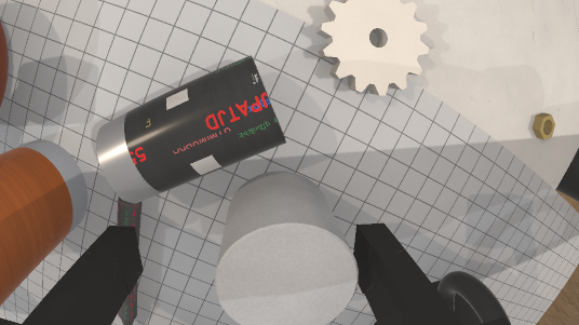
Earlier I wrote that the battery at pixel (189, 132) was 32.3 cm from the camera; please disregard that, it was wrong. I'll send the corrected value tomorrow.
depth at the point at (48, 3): 10.3 cm.
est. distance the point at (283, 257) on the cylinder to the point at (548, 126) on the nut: 16.3 cm.
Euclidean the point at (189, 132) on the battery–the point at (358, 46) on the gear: 6.8 cm.
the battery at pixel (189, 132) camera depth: 9.4 cm.
